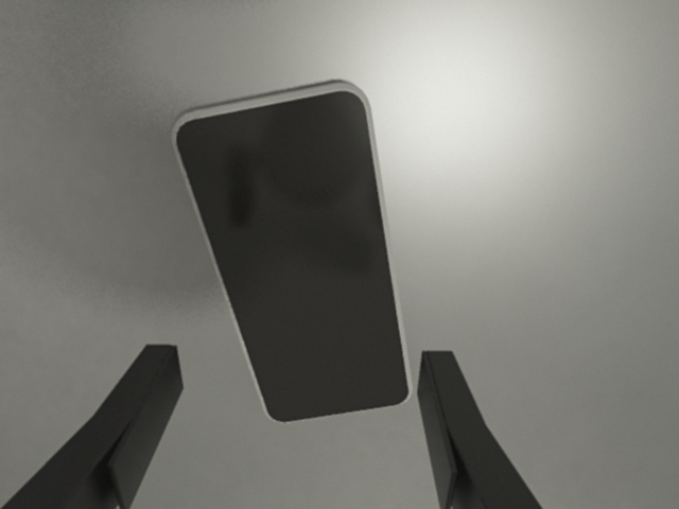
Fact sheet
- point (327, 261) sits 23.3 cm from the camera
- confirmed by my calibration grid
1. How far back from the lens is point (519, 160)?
22.3 cm
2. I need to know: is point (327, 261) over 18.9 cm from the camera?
Yes
